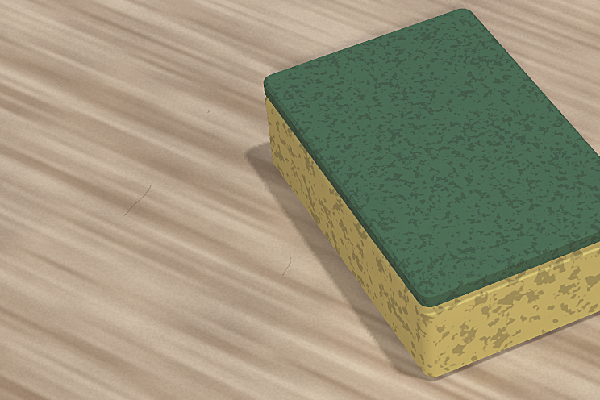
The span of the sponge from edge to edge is 8 cm.
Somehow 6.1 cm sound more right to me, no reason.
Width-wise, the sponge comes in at 8 cm.
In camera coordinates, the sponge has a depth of 68.7 cm.
